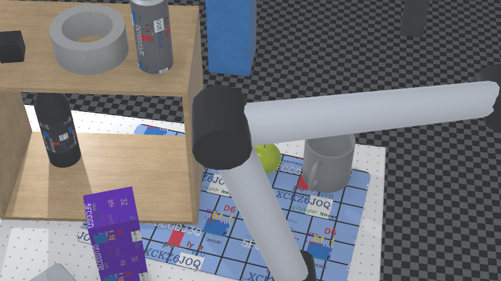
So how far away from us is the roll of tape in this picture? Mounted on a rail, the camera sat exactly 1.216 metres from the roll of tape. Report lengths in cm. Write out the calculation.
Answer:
Depth = 121.6 cm (from the question)
So the depth is 121.6 cm.
